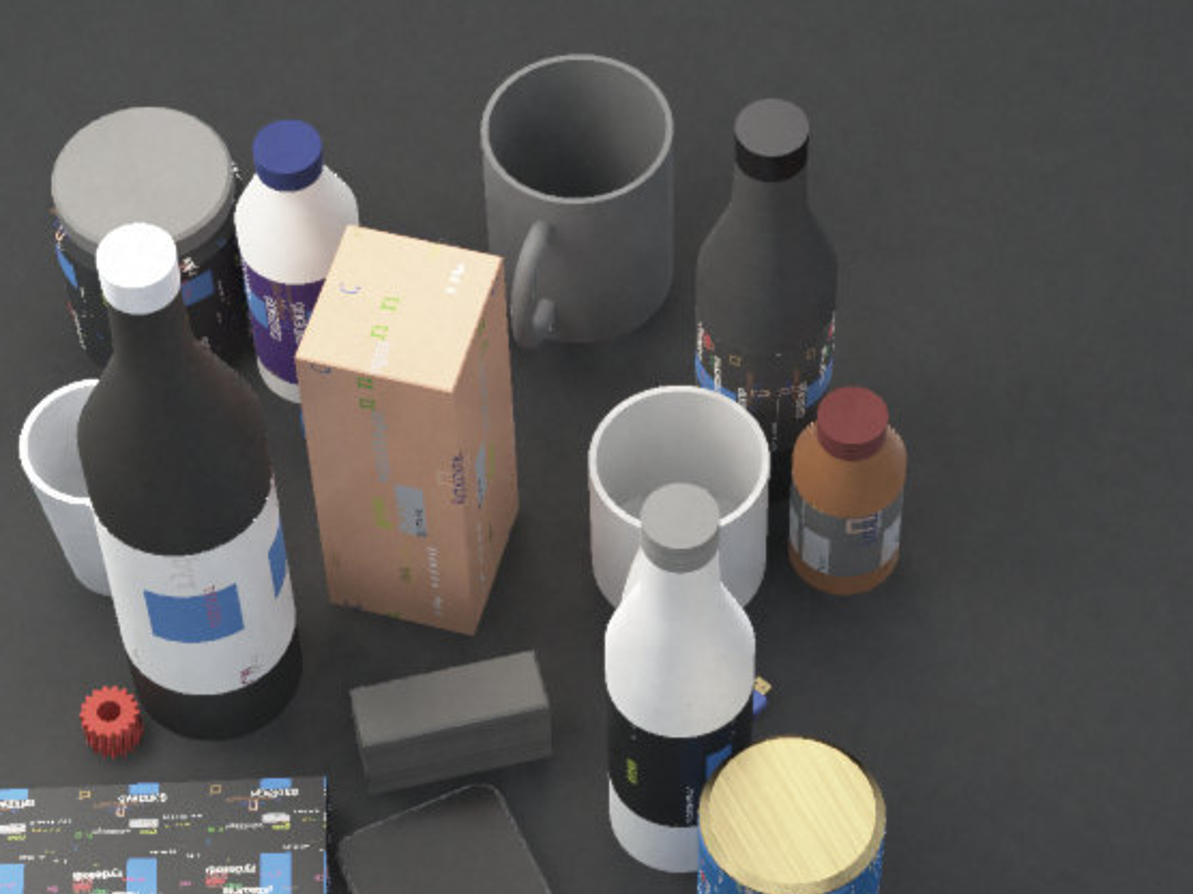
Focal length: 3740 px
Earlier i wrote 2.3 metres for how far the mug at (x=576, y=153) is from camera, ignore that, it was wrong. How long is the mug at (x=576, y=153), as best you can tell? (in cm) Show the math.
Depth ≈ 172.3 cm
Opposite edges: (571, 57), (591, 341)
Size in the image = √((591 - 571)² + (341 - 57)²) = 285 px
Physical size = depth × size in the image / focal length = 172.3 × 285 / 3740 = 13.1 cm
